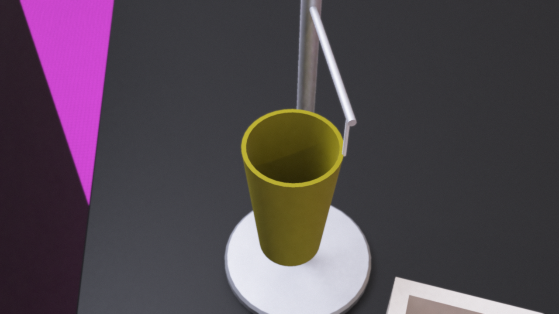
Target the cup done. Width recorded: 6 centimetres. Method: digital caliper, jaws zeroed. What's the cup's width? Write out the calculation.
Actual size = 6.0 cm (given)
There's nothing to calculate: the width is 6.0 cm.
